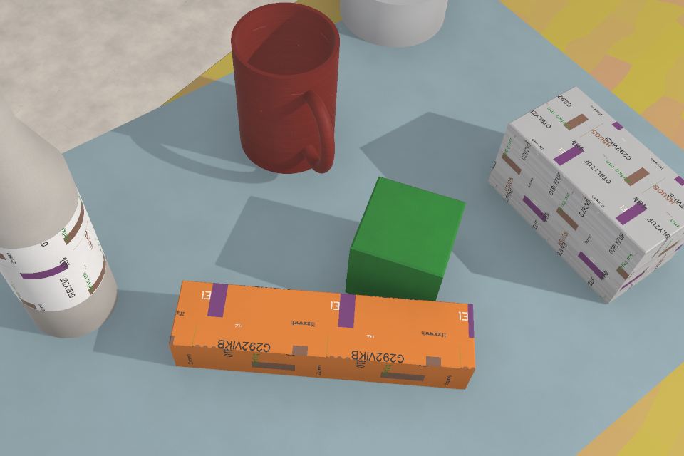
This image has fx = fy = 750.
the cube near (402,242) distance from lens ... 48.8 centimeters.
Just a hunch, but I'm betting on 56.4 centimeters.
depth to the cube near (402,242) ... 48.8 centimeters.
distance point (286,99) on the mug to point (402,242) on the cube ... 13.1 centimeters.
